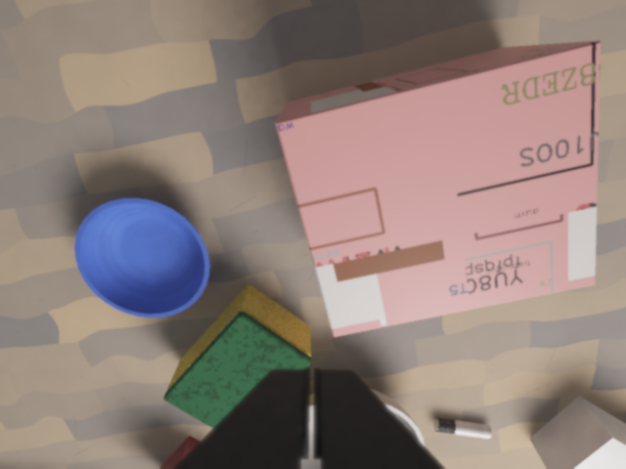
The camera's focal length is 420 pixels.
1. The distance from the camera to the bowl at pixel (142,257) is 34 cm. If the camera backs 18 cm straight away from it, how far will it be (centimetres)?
52 cm.
